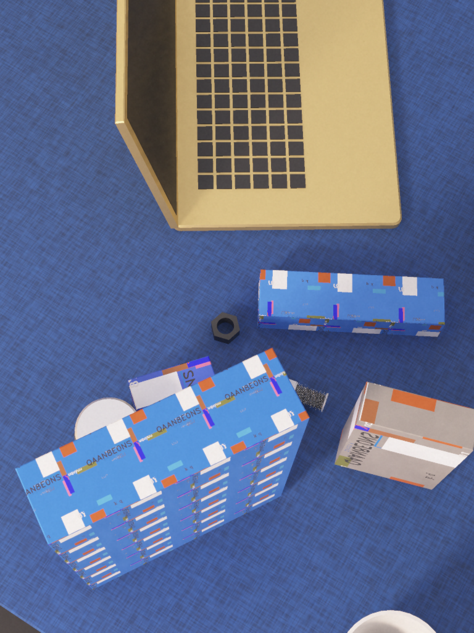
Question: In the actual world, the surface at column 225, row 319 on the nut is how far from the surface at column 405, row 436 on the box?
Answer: 258mm

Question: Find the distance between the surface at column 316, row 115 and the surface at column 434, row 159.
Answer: 133mm

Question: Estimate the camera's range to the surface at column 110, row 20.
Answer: 1175mm

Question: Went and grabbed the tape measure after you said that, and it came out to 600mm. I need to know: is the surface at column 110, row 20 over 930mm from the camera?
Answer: No

